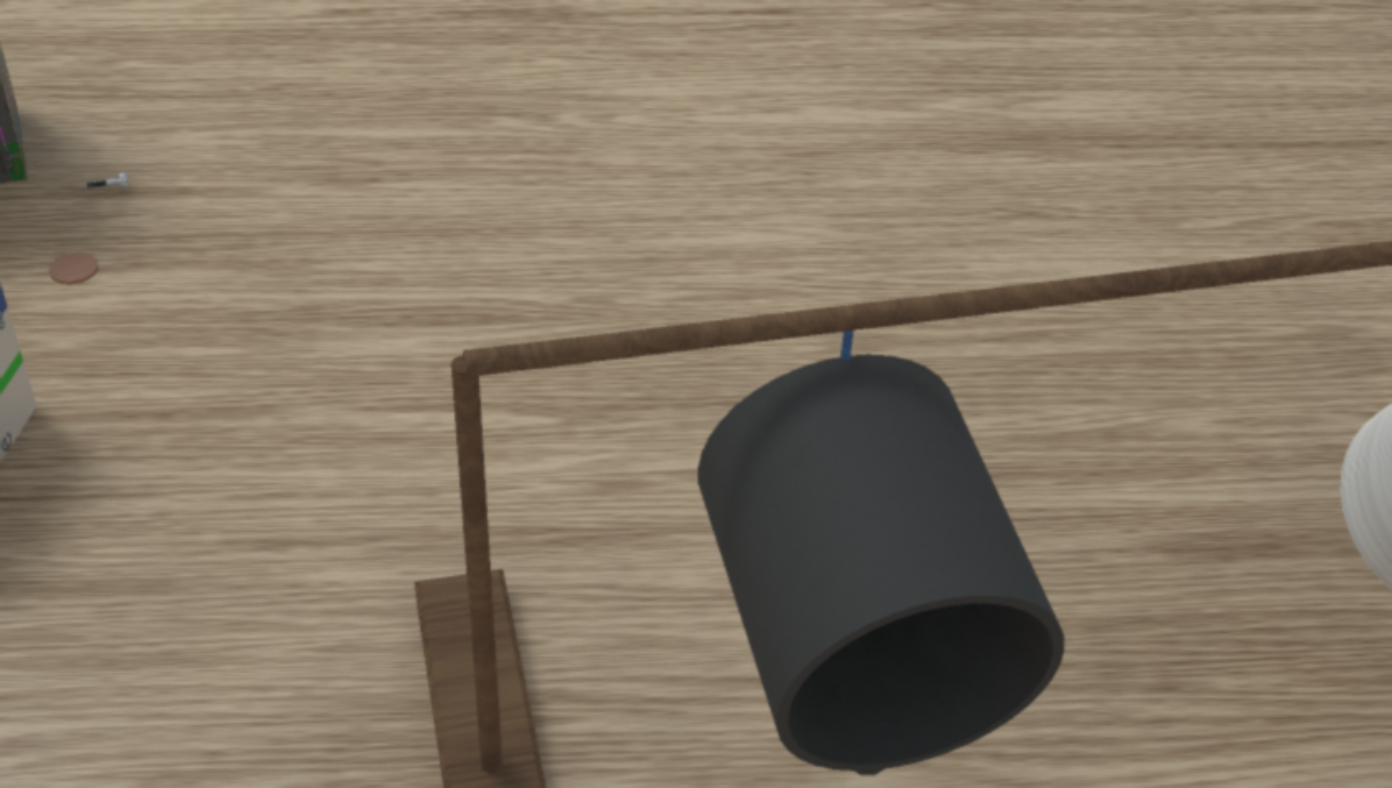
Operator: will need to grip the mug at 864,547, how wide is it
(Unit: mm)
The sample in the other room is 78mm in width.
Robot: 70
